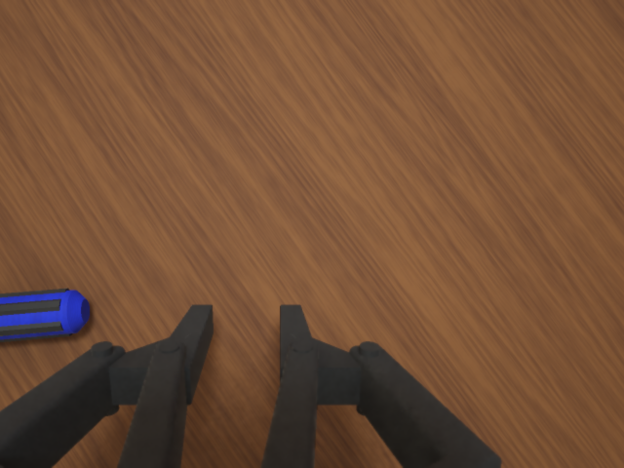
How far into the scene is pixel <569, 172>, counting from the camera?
6.7 inches.
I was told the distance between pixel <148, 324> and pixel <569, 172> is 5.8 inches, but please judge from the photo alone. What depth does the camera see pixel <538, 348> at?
6.3 inches.
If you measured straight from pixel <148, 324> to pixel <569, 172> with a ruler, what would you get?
6.3 inches.
